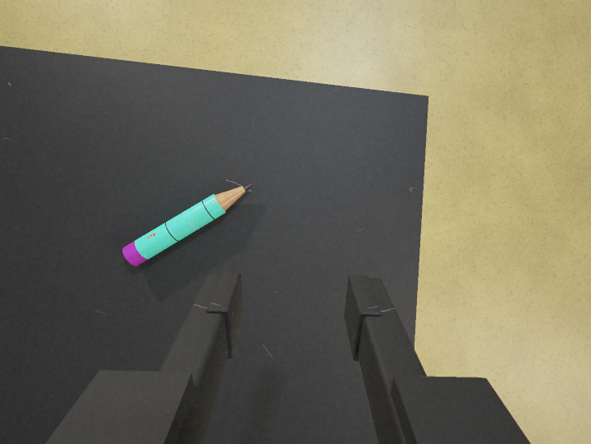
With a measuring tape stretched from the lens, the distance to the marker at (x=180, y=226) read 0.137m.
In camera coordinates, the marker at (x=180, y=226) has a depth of 0.137m.
